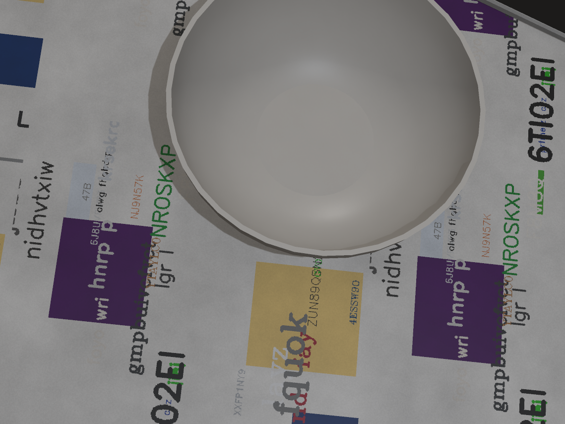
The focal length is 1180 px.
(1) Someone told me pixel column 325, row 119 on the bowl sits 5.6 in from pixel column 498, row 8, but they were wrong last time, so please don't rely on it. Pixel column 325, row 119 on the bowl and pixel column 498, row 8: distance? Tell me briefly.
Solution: 5.5 in
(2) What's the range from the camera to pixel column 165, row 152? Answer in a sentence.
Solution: I'd estimate 28.8 in.
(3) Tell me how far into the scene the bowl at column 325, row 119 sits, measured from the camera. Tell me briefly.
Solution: Depth: 29.2 in.
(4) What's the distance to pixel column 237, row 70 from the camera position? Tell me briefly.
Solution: Maybe 28.9 in.
